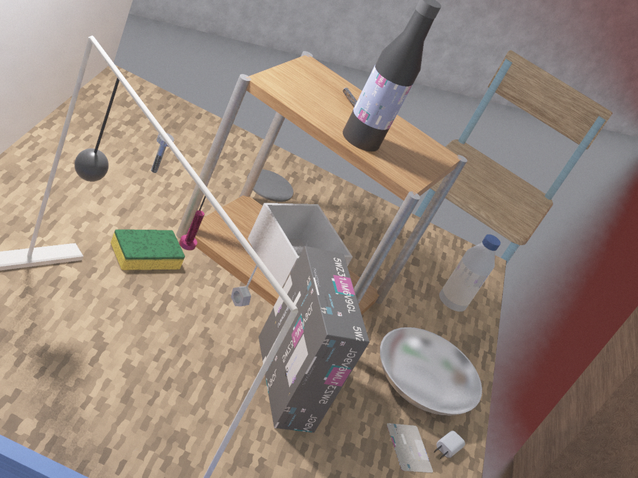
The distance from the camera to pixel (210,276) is 1.485 meters.
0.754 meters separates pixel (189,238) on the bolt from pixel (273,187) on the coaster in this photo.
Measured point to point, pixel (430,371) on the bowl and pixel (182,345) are 0.427 meters apart.
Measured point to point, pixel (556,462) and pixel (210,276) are 1.487 meters apart.
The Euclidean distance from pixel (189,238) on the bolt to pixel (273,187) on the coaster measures 0.754 meters.
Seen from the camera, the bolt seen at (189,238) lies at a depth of 1.01 meters.
